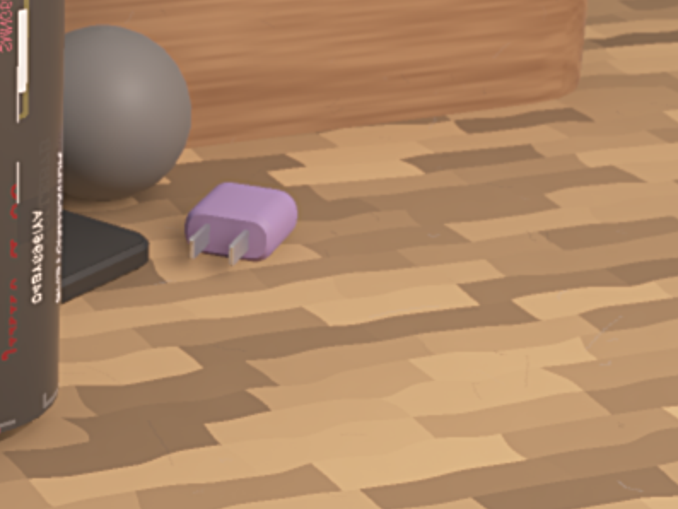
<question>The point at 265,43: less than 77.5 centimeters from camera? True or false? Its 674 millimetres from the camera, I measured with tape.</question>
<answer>True</answer>
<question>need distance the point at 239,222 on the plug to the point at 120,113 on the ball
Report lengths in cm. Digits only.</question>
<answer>4.3</answer>
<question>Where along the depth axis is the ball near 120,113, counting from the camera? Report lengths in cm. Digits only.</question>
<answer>60.3</answer>
